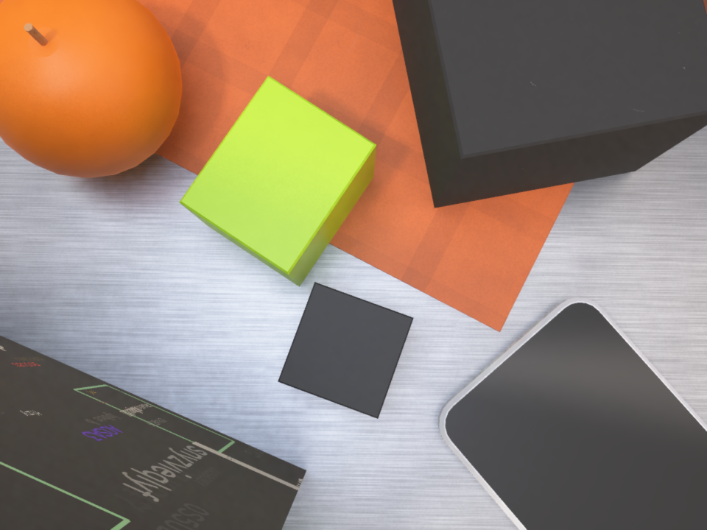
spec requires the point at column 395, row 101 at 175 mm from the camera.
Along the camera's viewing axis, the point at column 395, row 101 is 278 mm out.
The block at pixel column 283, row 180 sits 228 mm from the camera.
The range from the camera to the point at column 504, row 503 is 253 mm.
